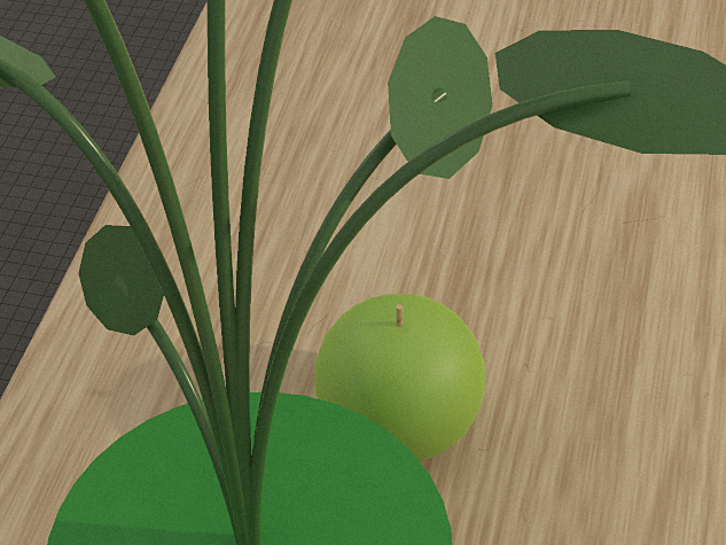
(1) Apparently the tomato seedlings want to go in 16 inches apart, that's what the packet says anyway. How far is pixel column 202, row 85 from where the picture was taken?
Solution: 31 inches
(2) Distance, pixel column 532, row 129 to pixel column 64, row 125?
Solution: 17 inches
